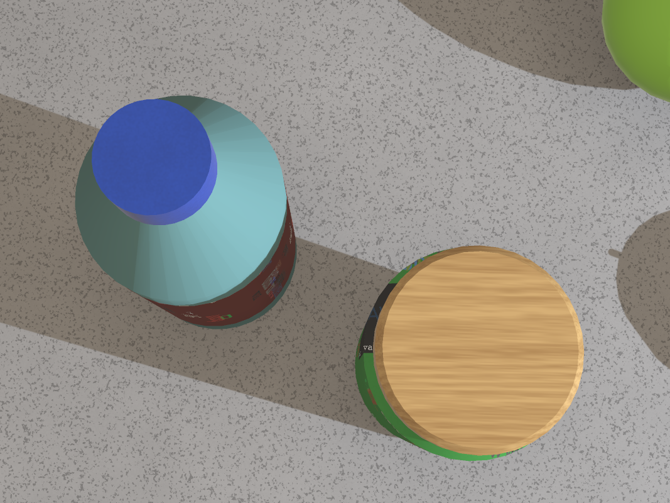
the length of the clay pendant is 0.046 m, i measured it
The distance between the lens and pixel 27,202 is 0.381 m.
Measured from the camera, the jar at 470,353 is 0.255 m away.
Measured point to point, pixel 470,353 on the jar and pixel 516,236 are 0.135 m apart.
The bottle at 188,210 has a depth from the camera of 0.238 m.
